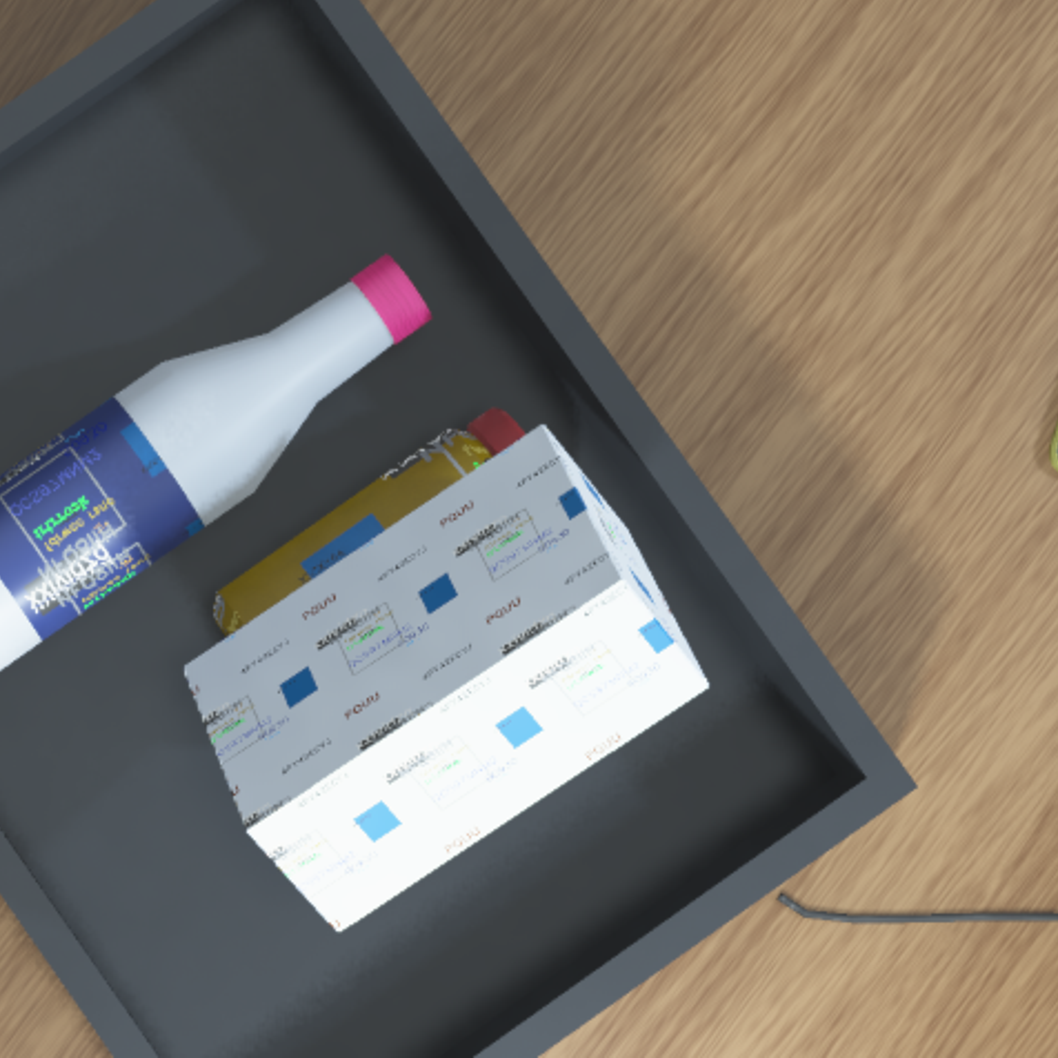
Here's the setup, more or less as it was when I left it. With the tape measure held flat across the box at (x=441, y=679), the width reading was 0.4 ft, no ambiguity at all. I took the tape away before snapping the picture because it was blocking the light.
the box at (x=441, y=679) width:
0.4 ft
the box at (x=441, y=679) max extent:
0.6 ft
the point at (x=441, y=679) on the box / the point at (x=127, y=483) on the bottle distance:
0.6 ft
